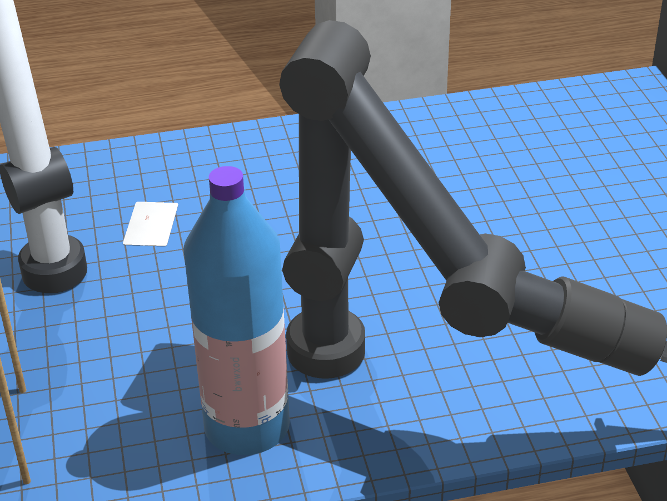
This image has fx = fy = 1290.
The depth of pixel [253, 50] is 333.6 cm.
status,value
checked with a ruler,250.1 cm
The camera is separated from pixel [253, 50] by 250.1 cm.
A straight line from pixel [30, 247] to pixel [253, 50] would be 145.7 cm long.
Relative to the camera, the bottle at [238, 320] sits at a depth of 87.8 cm.
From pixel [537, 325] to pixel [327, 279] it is 17 cm.
